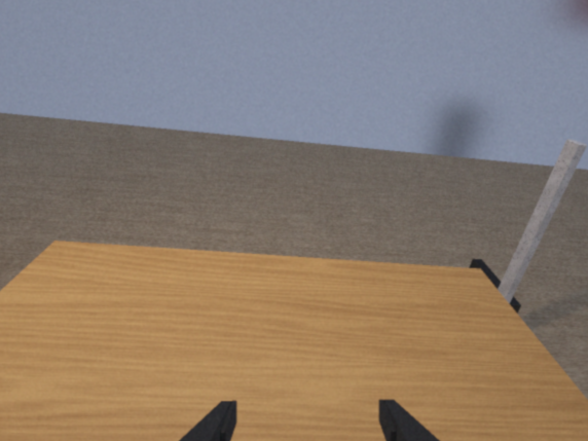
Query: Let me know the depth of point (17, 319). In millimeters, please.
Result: The range from the camera to point (17, 319) is 463 mm.
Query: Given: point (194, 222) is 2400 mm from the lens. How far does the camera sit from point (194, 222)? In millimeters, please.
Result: The camera sees point (194, 222) at a depth of 2400 mm.
